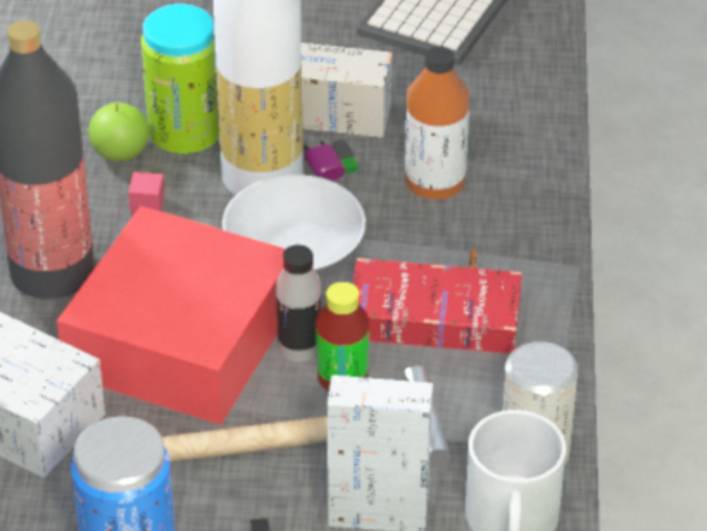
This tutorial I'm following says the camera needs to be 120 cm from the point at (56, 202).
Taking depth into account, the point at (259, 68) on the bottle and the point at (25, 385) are 42 cm apart.
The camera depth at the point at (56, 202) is 226 cm.
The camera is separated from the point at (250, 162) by 242 cm.
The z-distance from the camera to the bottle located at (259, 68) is 233 cm.
